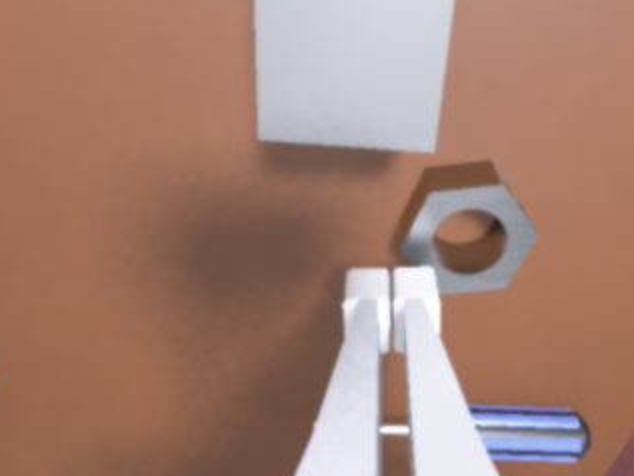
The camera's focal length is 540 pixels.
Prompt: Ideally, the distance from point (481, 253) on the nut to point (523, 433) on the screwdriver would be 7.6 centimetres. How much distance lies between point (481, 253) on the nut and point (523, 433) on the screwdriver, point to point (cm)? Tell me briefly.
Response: Around 7.1 centimetres.

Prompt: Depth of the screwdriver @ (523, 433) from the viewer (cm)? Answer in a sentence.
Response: It's 17.9 centimetres away.

